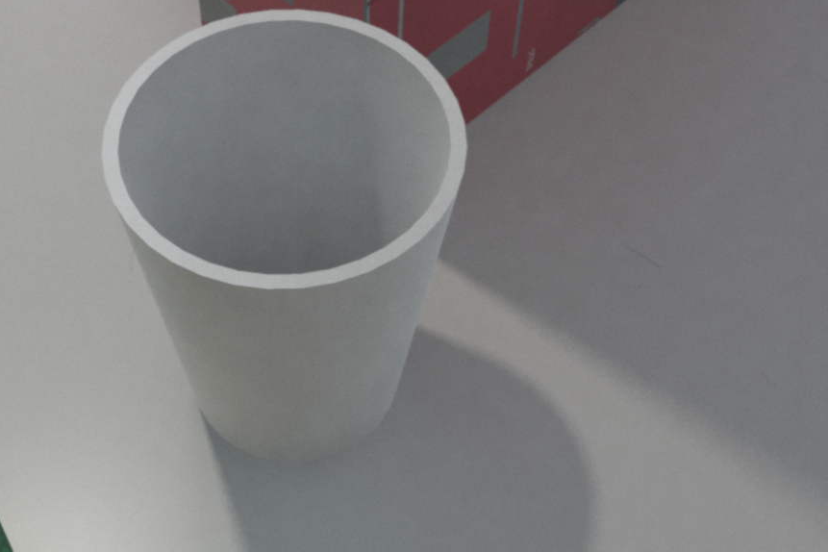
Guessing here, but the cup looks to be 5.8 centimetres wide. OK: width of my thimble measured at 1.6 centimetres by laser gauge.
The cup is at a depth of 32.6 centimetres.
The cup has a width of 6.5 centimetres.
